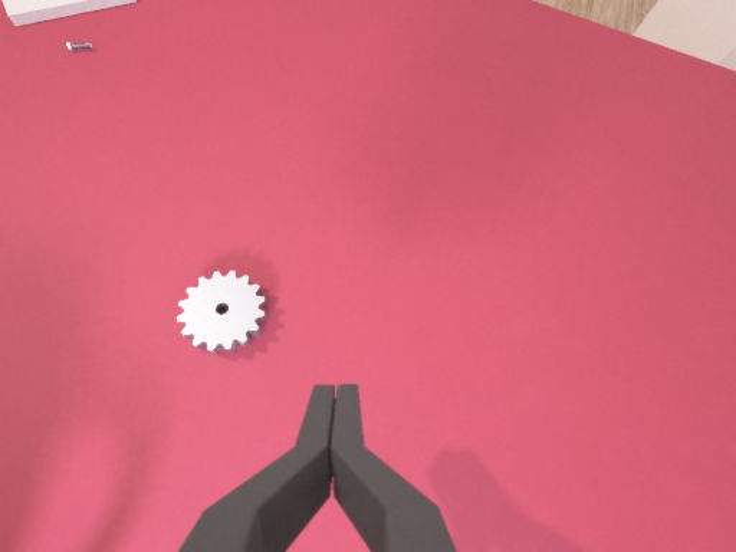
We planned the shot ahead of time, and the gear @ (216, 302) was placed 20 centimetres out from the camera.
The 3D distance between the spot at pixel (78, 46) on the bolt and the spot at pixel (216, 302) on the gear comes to 24.5 centimetres.
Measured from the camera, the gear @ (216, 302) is 20 centimetres away.
